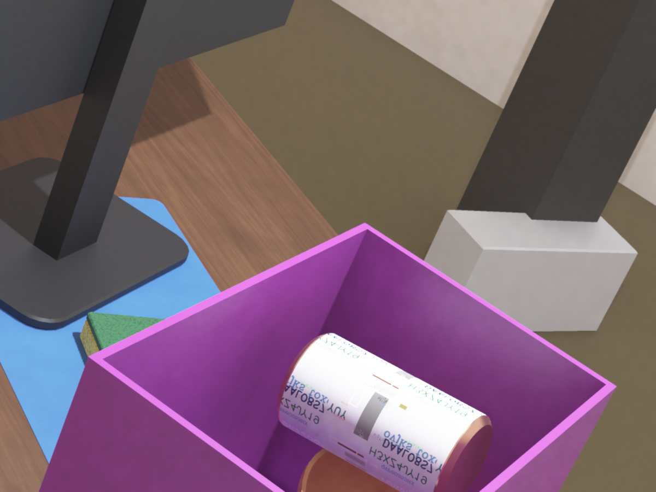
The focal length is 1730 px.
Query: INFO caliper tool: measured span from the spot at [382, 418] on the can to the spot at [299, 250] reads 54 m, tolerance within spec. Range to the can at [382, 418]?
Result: About 103.9 centimetres from the camera.
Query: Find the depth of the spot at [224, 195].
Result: 160.4 centimetres.
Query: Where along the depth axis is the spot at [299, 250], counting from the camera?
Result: It's 156.8 centimetres away.
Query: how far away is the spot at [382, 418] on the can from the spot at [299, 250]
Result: About 54.2 centimetres, going by the photo. Is 54 m a typo?
